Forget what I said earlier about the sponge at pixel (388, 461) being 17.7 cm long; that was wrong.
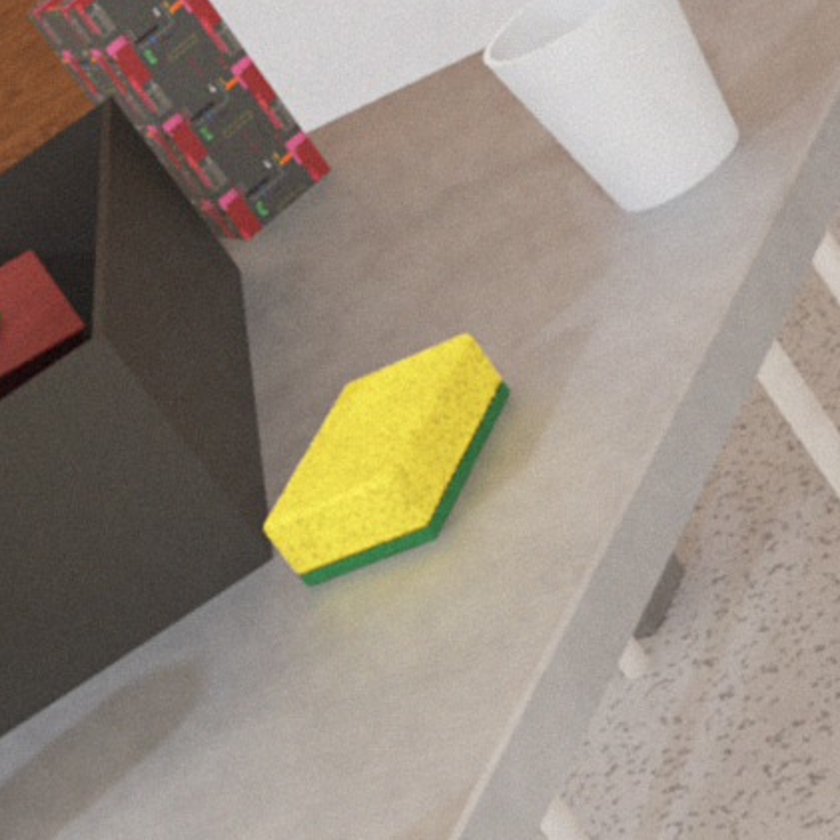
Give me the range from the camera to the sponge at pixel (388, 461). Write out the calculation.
True size ~ 11.8 cm
Endpoints: (320, 582), (464, 336)
Size in pixels = sqrt((464 - 320)**2 + (582 - 336)**2) = 285 px
Focal length ~ 2870 px
Depth = focal length * true size / size in pixels = 2870 * 11.8 / 285 = 118.8 cm
